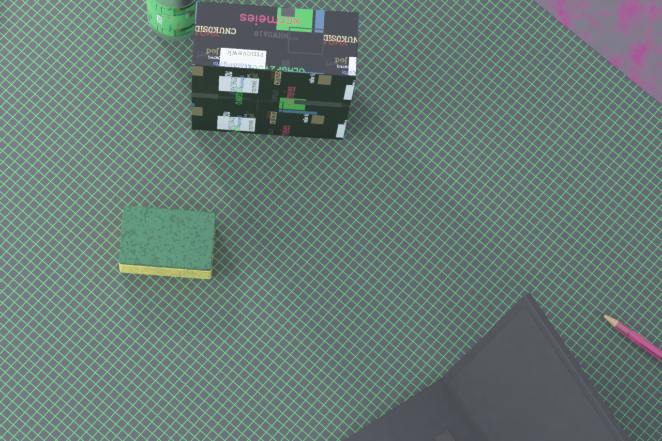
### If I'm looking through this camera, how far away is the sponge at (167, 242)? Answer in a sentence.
The camera is separated from the sponge at (167, 242) by 2.29 m.

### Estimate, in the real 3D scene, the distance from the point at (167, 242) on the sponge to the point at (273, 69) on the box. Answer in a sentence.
The Euclidean distance from the point at (167, 242) on the sponge to the point at (273, 69) on the box measures 0.23 m.

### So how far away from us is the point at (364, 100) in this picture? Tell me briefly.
The point at (364, 100) sits 2.38 m from the camera.

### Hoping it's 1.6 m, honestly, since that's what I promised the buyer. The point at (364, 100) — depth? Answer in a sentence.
Measured from the camera, the point at (364, 100) is 2.38 m away.

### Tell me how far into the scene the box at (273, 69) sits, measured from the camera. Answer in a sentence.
Relative to the camera, the box at (273, 69) sits at a depth of 2.17 m.

